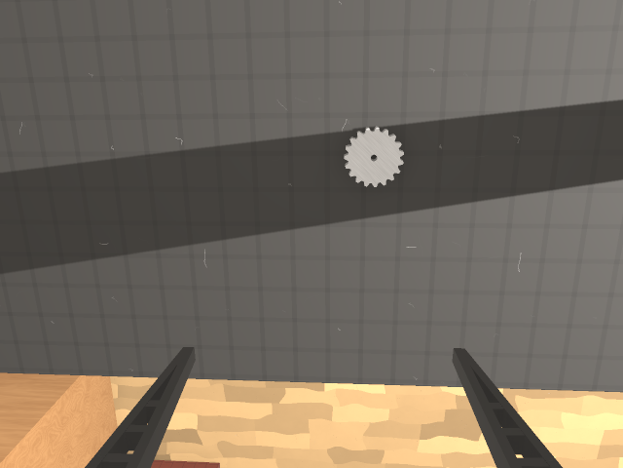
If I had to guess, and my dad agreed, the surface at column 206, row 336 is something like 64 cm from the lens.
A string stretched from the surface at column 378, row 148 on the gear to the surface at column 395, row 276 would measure 11.5 cm.
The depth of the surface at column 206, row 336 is 46.7 cm.
